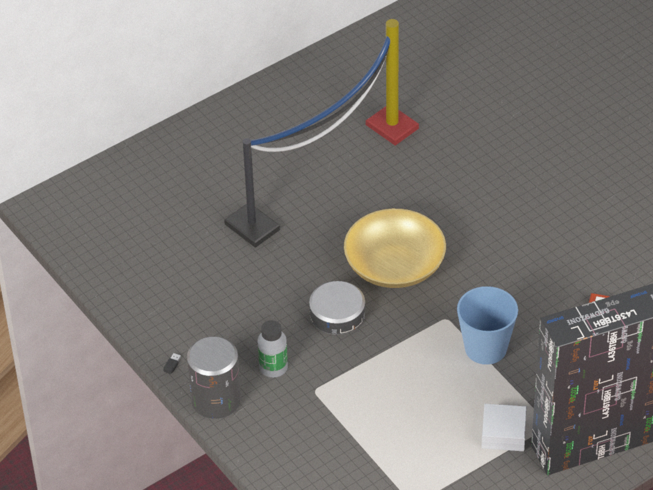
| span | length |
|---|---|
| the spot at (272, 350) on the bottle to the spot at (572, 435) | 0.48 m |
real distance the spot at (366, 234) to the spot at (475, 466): 0.48 m
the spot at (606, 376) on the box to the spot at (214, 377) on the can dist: 0.58 m
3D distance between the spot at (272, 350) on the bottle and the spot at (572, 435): 0.48 m
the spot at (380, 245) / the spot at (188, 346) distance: 0.37 m
